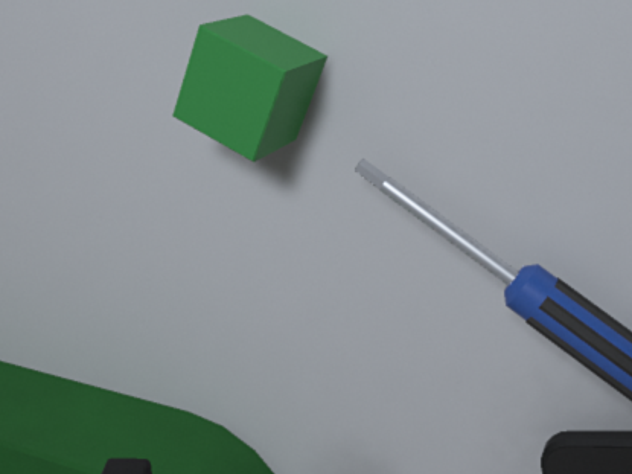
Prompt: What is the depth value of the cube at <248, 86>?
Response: Roughly 24.1 cm.

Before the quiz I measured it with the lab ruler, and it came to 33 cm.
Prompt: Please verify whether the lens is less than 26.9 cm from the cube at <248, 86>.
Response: nope

